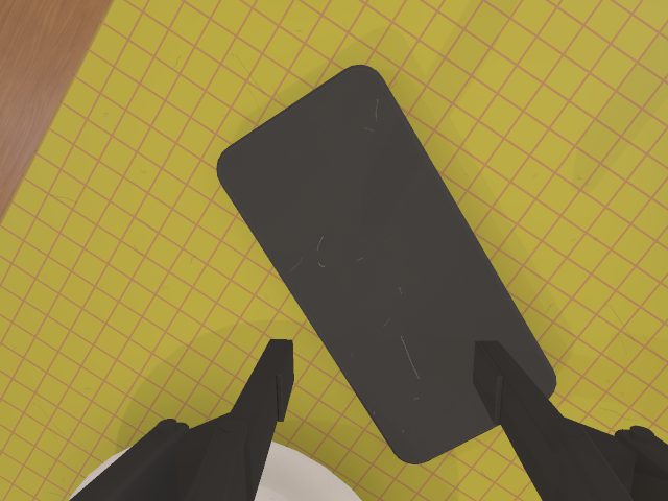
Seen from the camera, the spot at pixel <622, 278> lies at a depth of 0.183 m.
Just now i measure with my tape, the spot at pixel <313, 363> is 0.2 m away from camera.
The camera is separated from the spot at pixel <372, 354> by 0.189 m.
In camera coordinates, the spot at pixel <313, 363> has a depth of 0.2 m.
